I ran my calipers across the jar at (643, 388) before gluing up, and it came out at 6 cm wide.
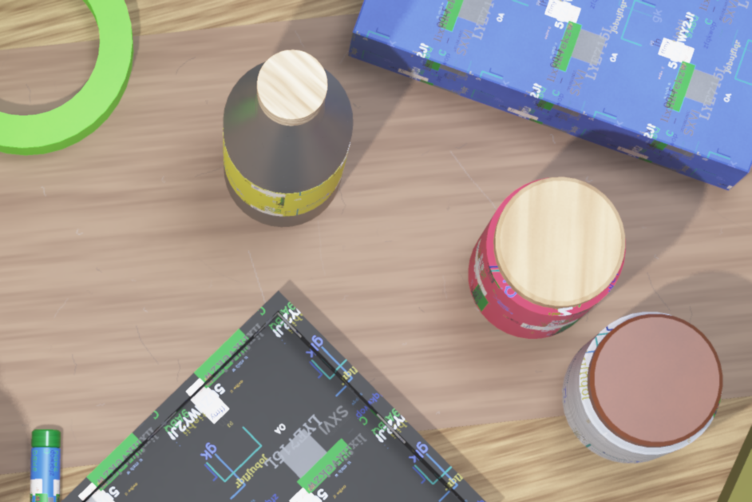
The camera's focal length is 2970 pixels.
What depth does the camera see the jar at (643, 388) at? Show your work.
Actual span ≈ 6.0 cm (from the question)
Edge pixels: (598, 333), (688, 443)
Apparent span = √((688 - 598)² + (443 - 333)²) = 142 px
Distance = focal length × actual span / apparent span = 2970 × 6.0 / 142 = 125.5 cm
